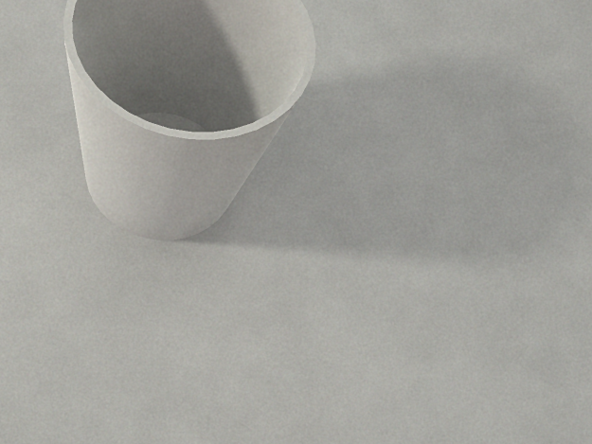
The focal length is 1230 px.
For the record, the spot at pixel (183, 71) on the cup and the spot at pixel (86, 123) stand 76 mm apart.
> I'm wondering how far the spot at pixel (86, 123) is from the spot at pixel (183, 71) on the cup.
76 mm
